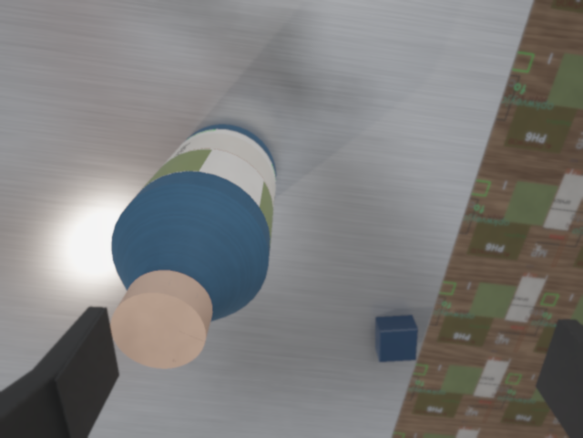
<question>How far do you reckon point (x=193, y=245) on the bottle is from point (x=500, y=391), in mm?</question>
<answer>1563 millimetres</answer>
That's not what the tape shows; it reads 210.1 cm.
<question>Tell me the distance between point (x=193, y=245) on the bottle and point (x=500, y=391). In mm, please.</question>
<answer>2101 millimetres</answer>
